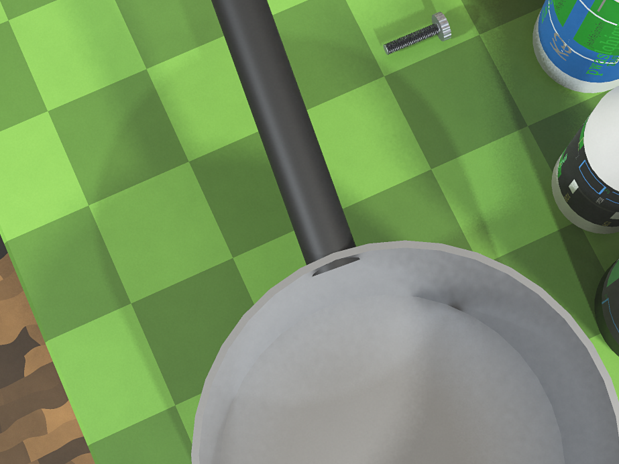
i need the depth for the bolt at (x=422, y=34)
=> About 0.61 m.
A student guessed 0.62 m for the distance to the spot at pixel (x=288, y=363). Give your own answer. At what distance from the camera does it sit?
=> About 0.57 m.
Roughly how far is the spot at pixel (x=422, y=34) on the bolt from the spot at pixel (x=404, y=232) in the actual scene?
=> About 0.1 m.
